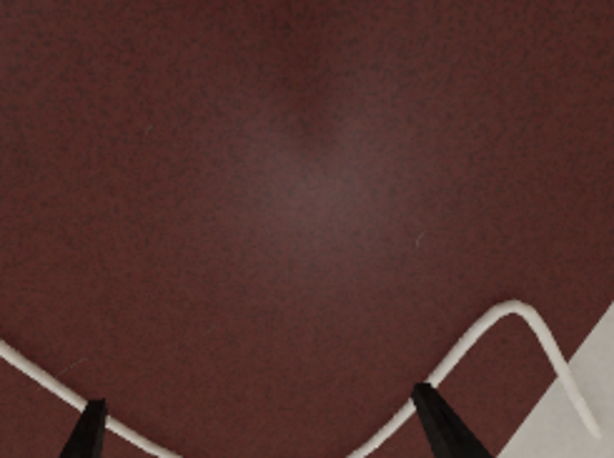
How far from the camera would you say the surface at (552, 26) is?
14.7 centimeters
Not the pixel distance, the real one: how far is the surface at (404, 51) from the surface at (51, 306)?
14.1 centimeters
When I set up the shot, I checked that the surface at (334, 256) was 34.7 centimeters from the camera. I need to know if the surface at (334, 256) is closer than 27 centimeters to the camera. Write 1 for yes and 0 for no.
0
